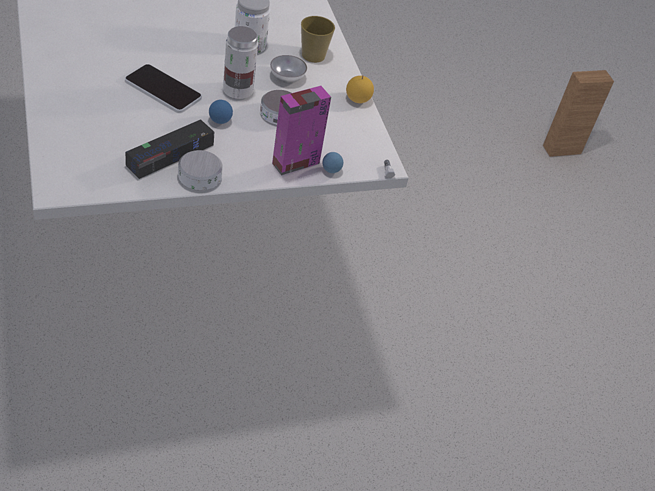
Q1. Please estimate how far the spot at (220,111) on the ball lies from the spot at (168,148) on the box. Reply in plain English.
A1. Roughly 0.15 metres in a straight line.

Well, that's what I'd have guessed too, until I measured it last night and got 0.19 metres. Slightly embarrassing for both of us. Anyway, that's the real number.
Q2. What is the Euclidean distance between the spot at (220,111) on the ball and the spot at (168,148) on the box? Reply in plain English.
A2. According to the information above, 0.19 metres.

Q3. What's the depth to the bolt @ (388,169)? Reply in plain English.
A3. Depth: 2.29 metres.

